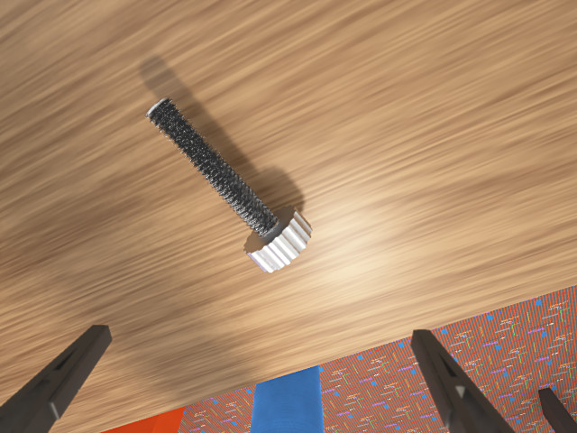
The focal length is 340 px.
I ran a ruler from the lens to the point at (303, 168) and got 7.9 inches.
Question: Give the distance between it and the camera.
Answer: 7.9 inches.

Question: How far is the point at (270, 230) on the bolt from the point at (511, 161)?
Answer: 5.8 inches.

